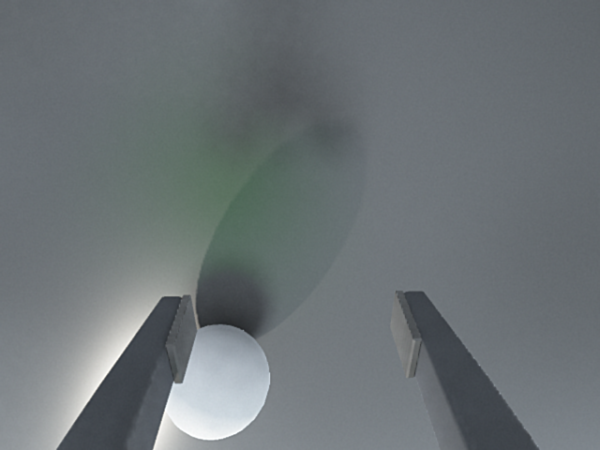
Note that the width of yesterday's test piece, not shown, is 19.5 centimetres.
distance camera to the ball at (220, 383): 18.5 centimetres
